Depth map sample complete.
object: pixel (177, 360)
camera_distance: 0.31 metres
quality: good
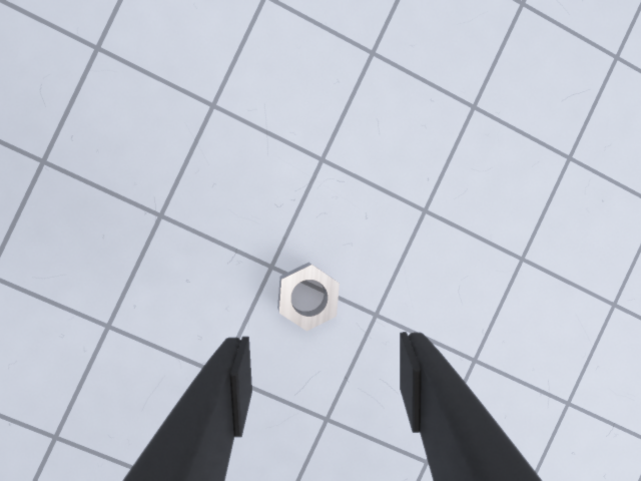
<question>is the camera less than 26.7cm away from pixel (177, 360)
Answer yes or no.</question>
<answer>no</answer>
